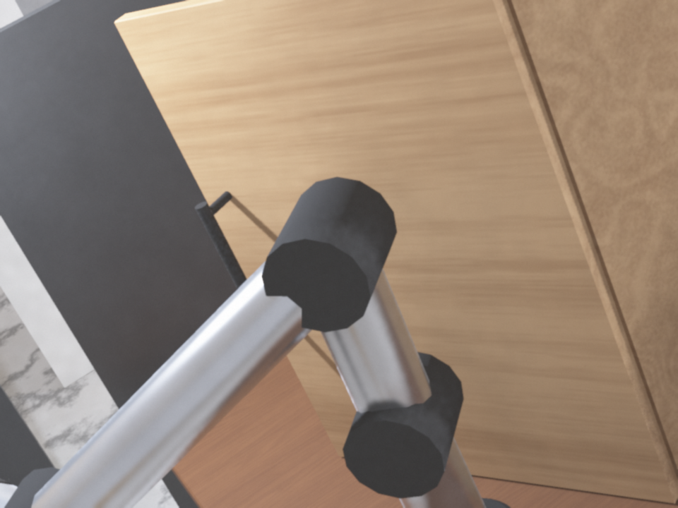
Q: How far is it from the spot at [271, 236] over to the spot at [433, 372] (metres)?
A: 0.198
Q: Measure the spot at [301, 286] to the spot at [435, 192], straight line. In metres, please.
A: 0.136
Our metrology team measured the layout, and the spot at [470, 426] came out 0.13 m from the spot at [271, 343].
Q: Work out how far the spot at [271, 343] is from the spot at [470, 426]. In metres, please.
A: 0.13
